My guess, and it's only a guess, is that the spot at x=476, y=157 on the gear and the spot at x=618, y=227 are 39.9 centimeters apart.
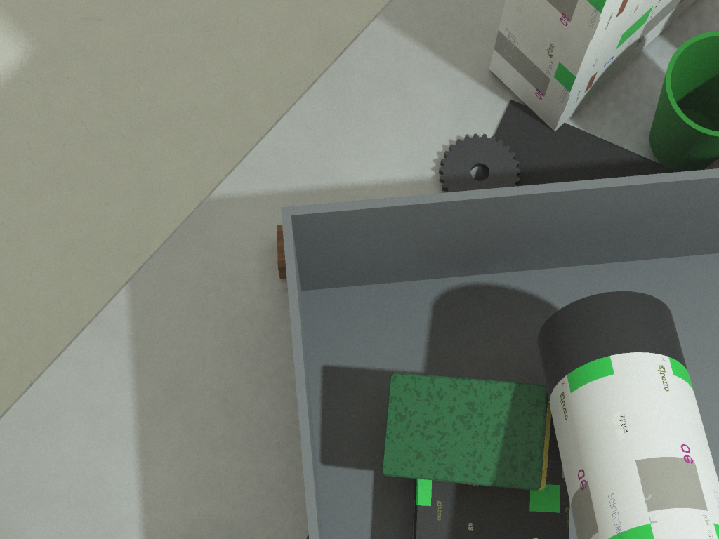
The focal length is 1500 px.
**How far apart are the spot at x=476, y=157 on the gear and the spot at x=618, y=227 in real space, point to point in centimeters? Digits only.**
12.8

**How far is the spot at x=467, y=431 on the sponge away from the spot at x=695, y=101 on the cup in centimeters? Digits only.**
27.6

